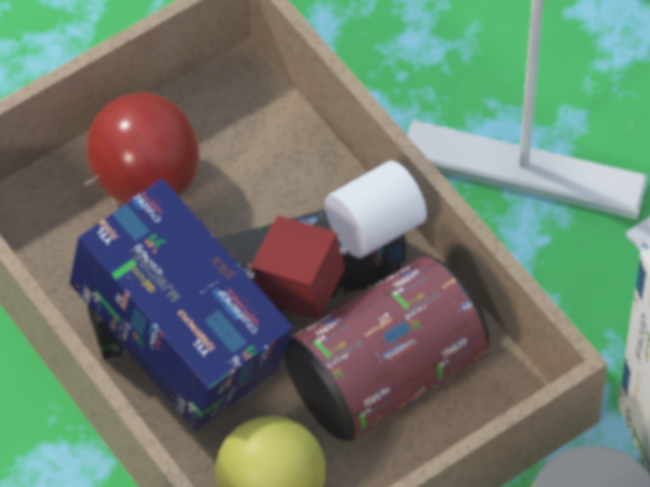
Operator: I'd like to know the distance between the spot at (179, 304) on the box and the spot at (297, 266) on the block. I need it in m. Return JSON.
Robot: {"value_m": 0.08}
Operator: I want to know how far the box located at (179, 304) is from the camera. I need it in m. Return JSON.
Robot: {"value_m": 1.81}
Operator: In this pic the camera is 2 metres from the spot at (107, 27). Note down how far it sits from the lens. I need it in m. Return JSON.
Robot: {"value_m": 2}
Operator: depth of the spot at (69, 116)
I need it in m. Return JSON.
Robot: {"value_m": 1.93}
